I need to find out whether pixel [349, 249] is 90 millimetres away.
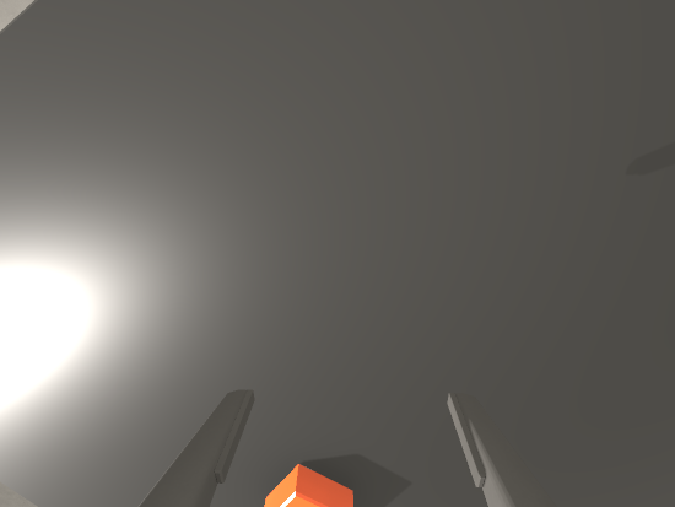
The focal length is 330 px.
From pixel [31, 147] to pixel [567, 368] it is 306 millimetres.
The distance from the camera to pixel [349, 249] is 169 millimetres.
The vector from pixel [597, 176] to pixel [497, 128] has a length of 57 millimetres.
